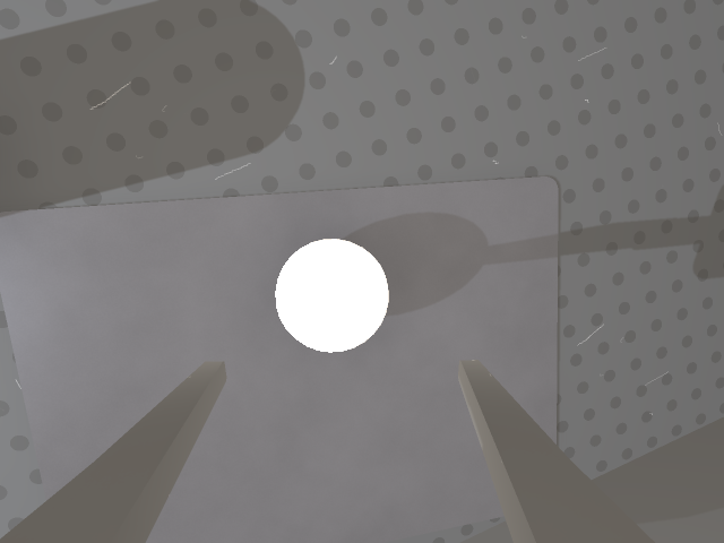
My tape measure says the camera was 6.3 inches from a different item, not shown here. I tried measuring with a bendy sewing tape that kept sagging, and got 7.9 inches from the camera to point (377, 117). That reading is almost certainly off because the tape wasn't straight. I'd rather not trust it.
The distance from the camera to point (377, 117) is 9 inches.
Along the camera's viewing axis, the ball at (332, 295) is 7 inches out.
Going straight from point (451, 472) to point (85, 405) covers 8.7 inches.
